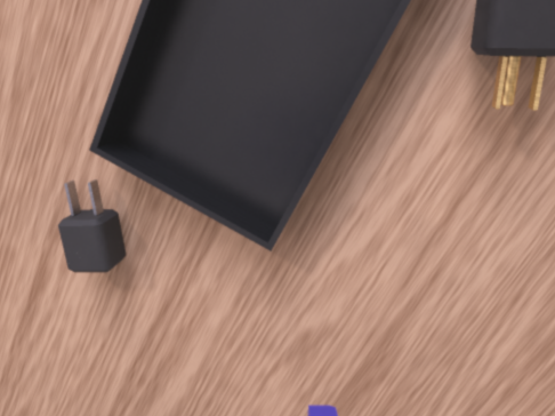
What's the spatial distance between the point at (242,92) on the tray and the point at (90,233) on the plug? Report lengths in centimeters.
9.9 centimeters
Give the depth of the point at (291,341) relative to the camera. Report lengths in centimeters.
25.5 centimeters
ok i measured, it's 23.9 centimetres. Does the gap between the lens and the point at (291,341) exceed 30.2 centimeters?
No
